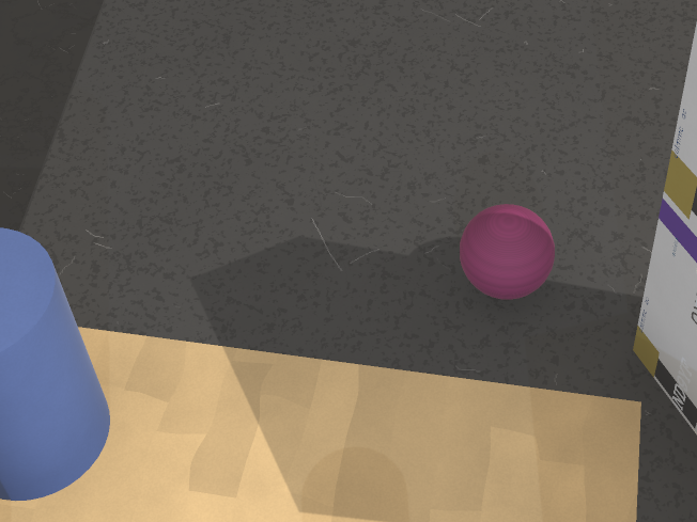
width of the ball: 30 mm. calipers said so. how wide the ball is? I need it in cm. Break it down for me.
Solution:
Real span ≈ 3.0 cm (your figure)
No estimate is needed, so the answer is 3.0 cm.
